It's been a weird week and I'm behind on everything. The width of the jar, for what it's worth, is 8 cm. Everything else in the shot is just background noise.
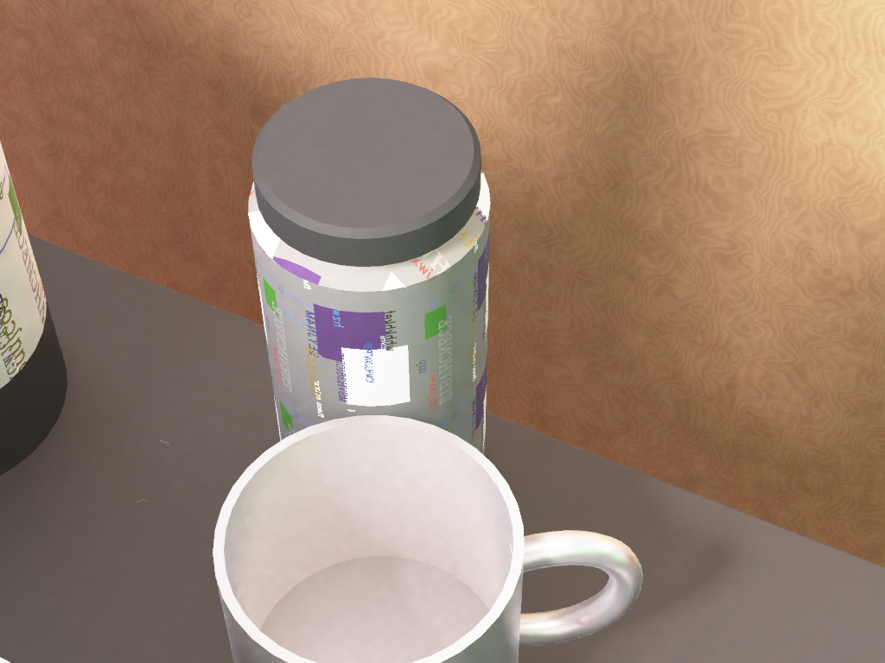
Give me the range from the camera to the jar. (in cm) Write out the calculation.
Physical span ≈ 8.0 cm, as given
Edge pixels: (255, 262), (488, 267)
Span in the image = sqrt((488 - 255)^2 + (267 - 262)^2) = 233 px
Focal length ≈ 1640 px
Distance from the camera = focal length * physical span / span in the image = 1640 * 8.0 / 233 = 56.3 cm
